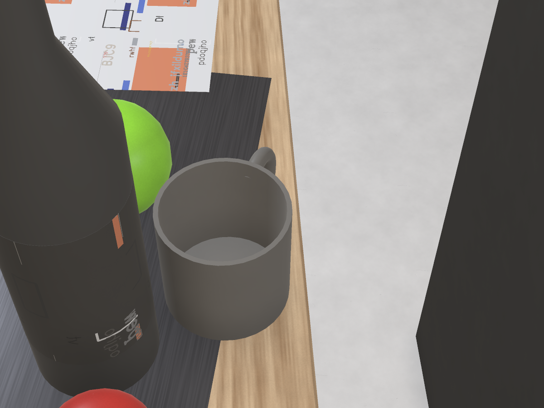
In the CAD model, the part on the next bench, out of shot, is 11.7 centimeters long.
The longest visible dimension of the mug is 11.2 centimeters.
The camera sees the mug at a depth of 60 centimeters.
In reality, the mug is 7.8 centimeters wide.
